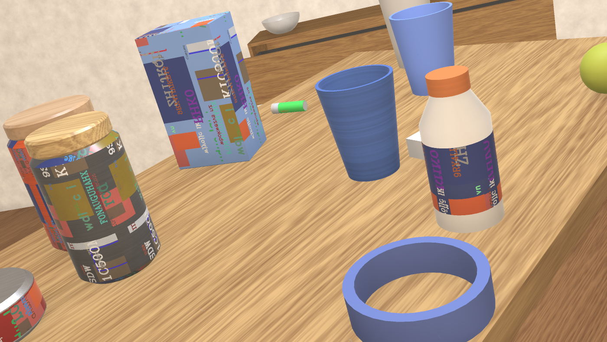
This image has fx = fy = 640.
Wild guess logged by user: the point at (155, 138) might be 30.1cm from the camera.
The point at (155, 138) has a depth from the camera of 315.2cm.
